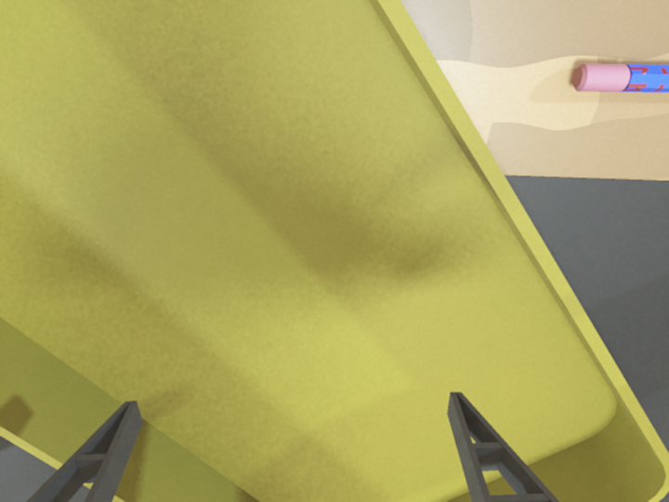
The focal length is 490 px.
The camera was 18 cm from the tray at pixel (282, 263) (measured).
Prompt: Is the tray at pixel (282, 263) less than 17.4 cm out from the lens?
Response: No

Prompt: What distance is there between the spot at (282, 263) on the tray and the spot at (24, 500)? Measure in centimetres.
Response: ~19.8 cm

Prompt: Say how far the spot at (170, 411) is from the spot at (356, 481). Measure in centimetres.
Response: ~10 cm

